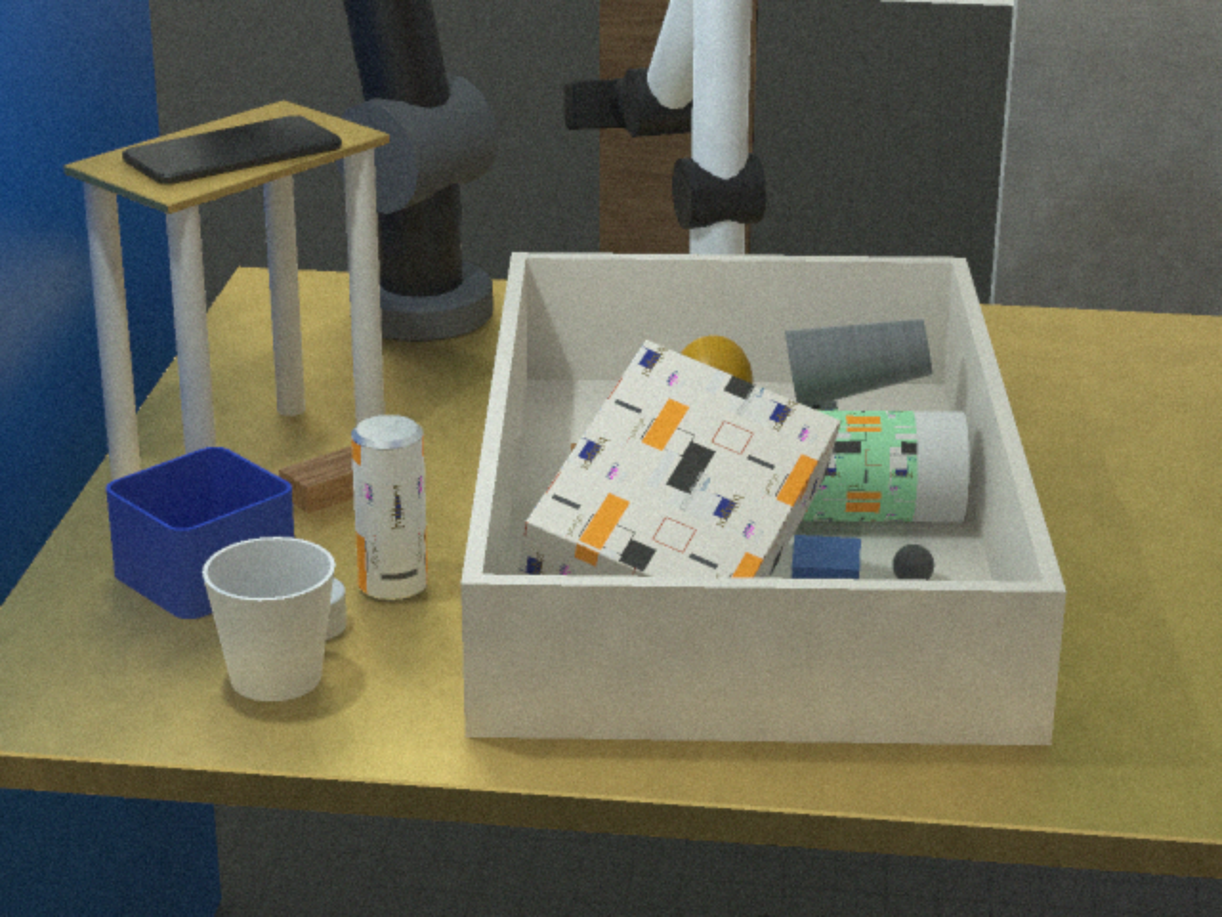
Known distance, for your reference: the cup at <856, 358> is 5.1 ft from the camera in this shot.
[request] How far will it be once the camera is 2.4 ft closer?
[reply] It works out to 2.7 ft.
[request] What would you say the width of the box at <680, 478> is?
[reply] 0.4 ft wide.
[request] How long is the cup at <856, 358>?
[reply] It's 0.3 ft long.
